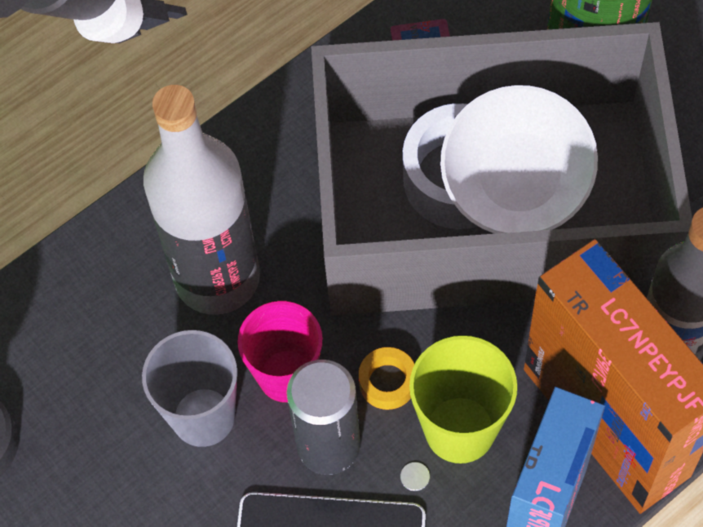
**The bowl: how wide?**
13 centimetres.

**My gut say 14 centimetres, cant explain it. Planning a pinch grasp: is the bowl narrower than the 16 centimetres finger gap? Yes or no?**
Yes.

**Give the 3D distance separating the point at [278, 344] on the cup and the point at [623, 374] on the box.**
34 centimetres.

